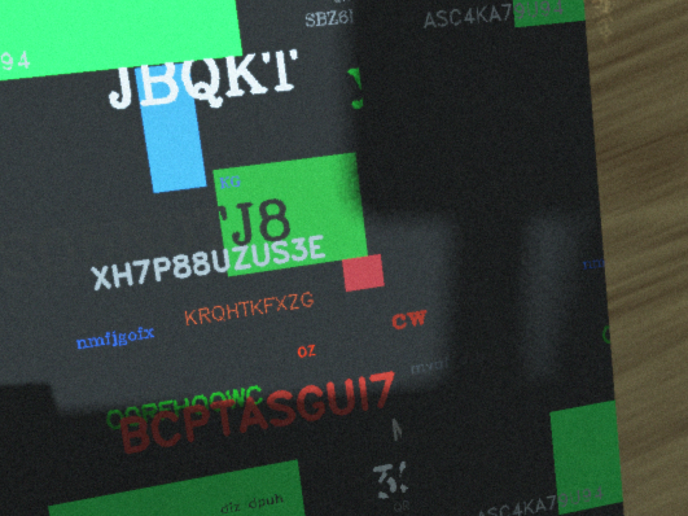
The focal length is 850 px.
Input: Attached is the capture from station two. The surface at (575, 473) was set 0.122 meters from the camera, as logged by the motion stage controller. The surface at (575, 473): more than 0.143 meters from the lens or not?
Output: no
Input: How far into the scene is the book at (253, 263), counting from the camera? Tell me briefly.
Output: The z-distance from the camera to the book at (253, 263) is 0.11 meters.
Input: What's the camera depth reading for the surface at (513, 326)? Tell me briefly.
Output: The camera is separated from the surface at (513, 326) by 0.118 meters.
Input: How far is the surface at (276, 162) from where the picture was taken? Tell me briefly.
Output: The surface at (276, 162) has a depth from the camera of 0.109 meters.
